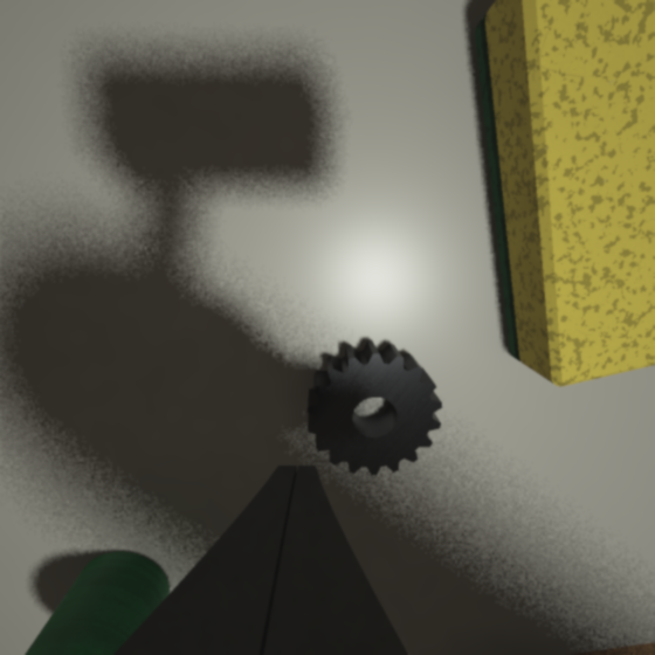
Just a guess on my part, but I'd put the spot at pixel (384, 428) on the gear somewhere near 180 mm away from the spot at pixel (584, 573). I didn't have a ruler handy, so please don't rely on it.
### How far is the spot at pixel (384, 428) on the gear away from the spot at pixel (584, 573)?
133 mm

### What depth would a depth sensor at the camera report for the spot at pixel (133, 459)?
144 mm

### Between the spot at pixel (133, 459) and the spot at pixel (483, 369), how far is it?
144 mm

